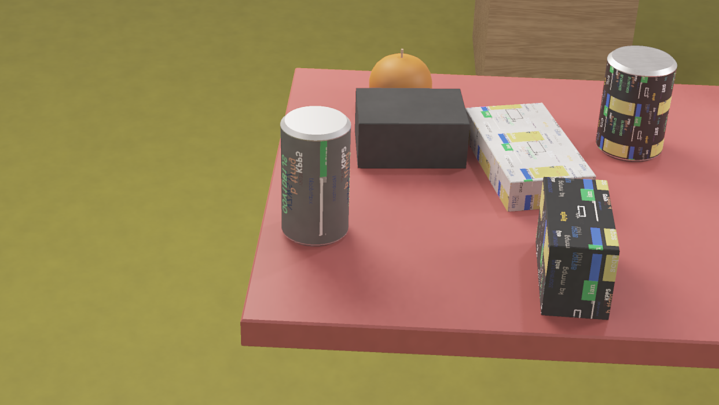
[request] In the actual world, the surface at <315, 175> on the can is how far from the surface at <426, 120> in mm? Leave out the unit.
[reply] 205
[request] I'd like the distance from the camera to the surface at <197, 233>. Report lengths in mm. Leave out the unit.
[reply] 2509
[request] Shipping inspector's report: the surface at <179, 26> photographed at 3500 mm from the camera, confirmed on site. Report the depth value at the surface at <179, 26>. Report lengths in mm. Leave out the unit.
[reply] 3500
